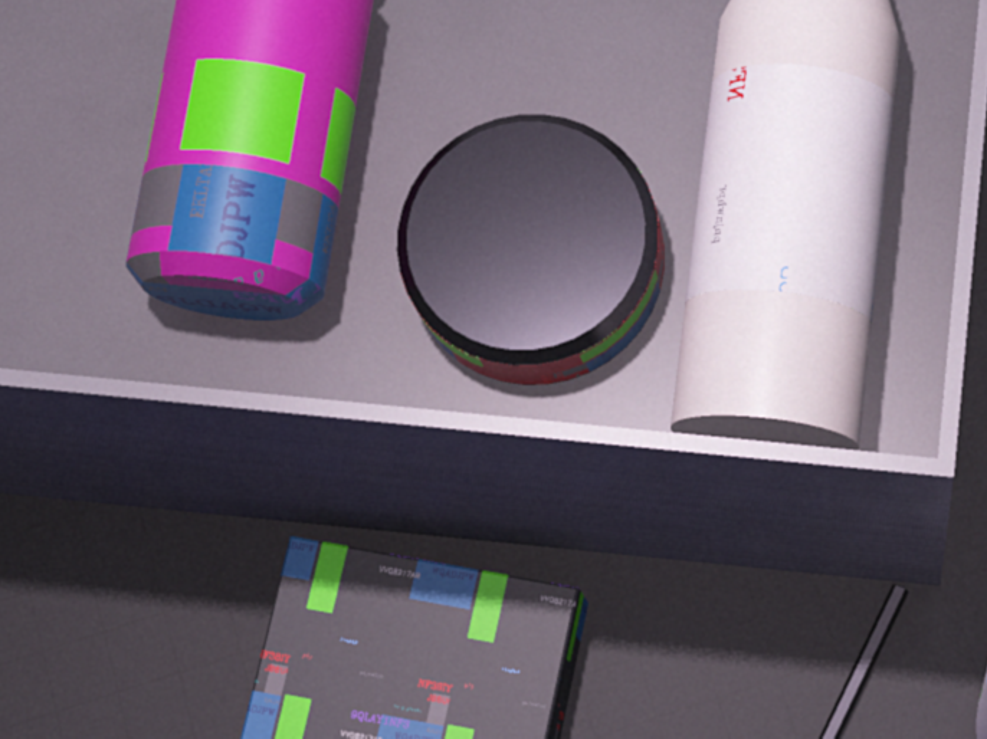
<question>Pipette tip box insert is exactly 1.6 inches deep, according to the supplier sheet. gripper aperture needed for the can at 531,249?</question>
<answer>approximately 3.3 inches</answer>
